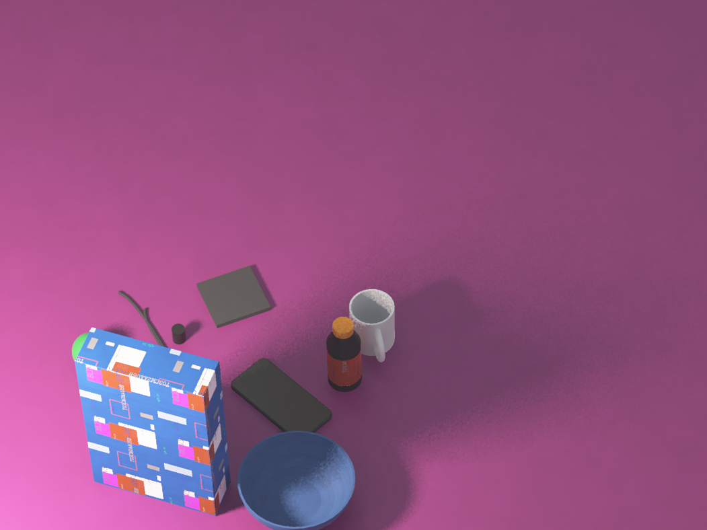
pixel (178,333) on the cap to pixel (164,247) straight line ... 0.19 m.
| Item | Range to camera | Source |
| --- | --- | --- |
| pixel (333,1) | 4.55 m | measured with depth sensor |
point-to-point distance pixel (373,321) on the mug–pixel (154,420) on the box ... 0.48 m.
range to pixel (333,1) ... 4.55 m.
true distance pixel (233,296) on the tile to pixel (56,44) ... 0.61 m.
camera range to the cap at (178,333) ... 4.1 m.
